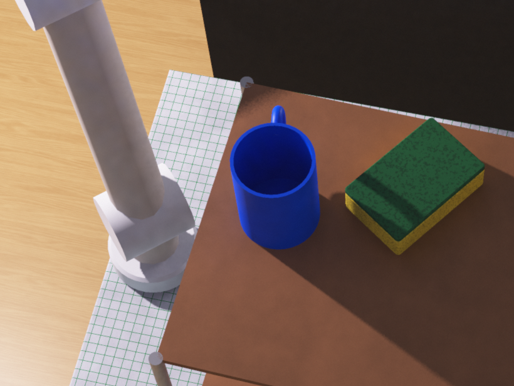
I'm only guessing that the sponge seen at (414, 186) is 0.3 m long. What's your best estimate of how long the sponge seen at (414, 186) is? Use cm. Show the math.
Distance: about 145.3 cm
Opposite edges: (366, 226), (462, 144)
Span in the image = sqrt((462 - 366)^2 + (226 - 144)^2) = 126 px
Focal length: about 1640 px
Physical span = distance * span in the image / focal length = 145.3 * 126 / 1640 = 11.2 cm
